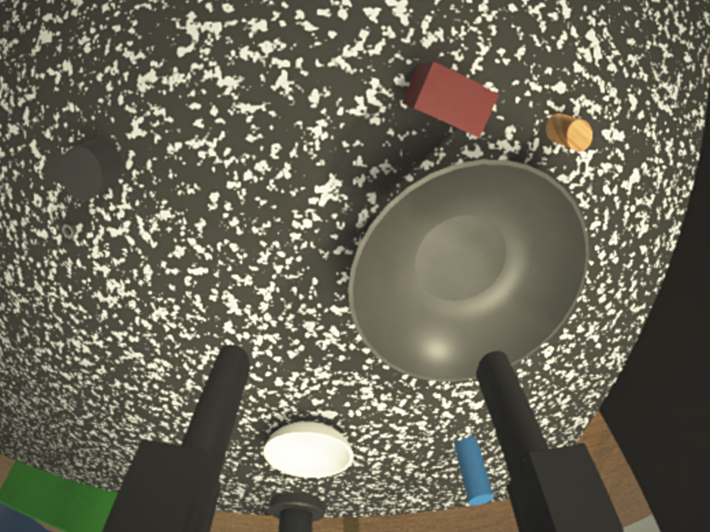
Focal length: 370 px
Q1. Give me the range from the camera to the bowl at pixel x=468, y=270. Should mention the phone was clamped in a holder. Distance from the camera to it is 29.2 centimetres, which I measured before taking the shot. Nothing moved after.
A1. 29.2 centimetres

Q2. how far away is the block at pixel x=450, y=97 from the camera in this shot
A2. 19 centimetres

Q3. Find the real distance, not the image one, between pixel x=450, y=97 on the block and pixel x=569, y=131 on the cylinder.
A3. 9.5 centimetres

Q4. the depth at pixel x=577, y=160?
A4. 25.1 centimetres

